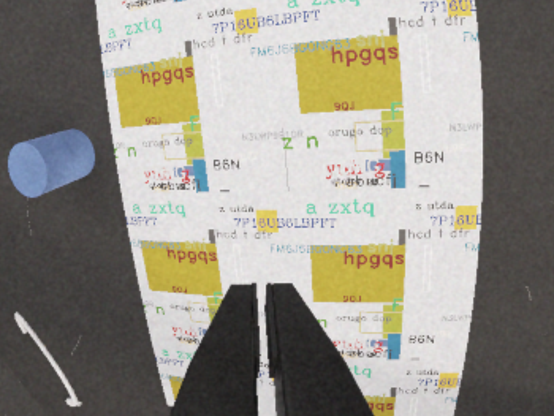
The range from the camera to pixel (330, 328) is 260 mm.
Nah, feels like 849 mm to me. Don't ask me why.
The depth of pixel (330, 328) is 260 mm.
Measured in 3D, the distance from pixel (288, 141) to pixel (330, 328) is 114 mm.
